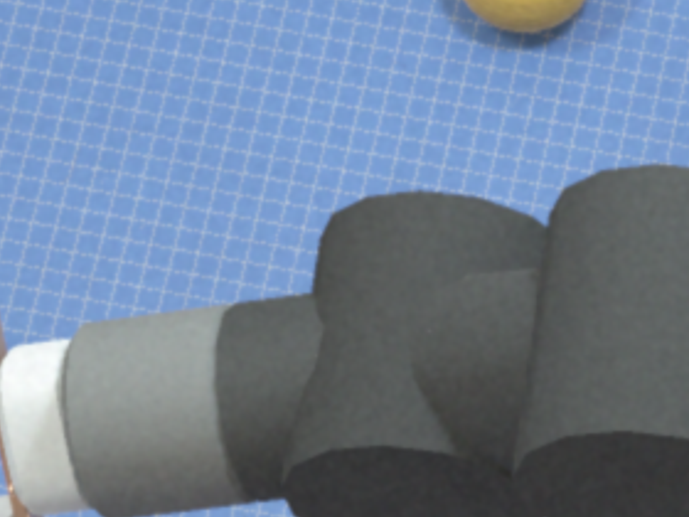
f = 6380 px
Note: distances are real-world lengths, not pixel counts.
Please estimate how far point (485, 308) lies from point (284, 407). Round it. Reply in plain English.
Estimated: 0.1 m.
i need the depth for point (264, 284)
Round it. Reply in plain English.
Roughly 2.6 m from the viewpoint.
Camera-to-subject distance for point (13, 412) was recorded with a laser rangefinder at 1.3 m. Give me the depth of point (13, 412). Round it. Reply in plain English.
1.3 m from the camera.
